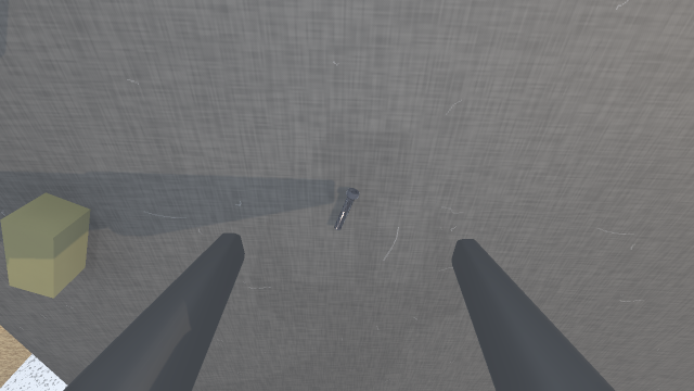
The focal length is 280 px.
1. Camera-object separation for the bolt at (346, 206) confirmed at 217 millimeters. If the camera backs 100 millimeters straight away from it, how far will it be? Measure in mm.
317
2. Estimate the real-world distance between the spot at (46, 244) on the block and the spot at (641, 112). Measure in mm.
420
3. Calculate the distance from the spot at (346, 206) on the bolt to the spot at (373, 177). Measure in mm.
31
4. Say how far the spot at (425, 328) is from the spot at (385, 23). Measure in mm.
301
